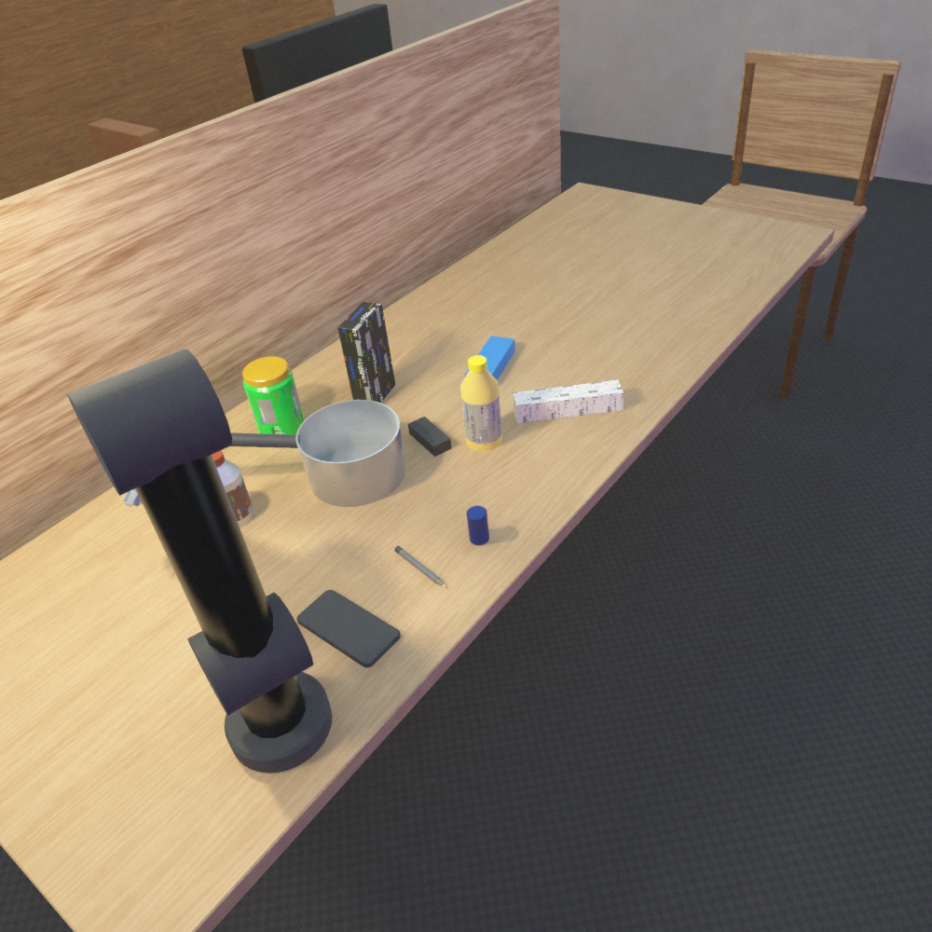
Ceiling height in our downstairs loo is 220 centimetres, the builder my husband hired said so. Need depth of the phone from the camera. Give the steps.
Actual span ≈ 6.6 cm
Edges: (335, 647), (361, 608)
Apparent span = √((361 − 335)² + (647 − 608)²) = 47 px
Focal length ≈ 810 px
Depth = focal length × actual span ÷ apparent span = 810 × 6.6 ÷ 47 = 113.7 cm
